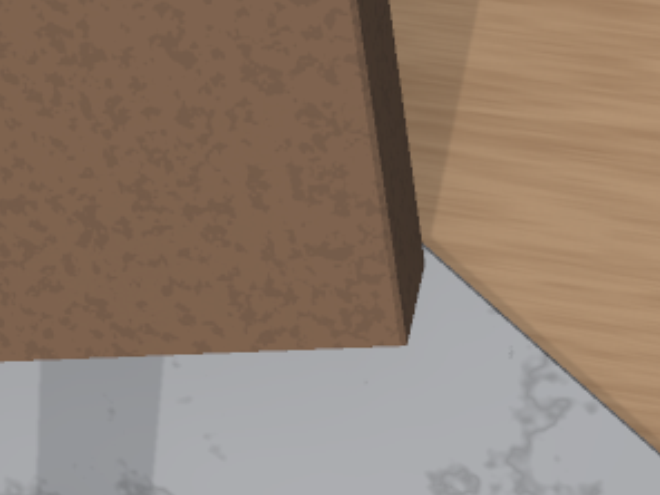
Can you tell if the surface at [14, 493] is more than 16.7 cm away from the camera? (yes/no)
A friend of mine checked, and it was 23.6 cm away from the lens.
yes
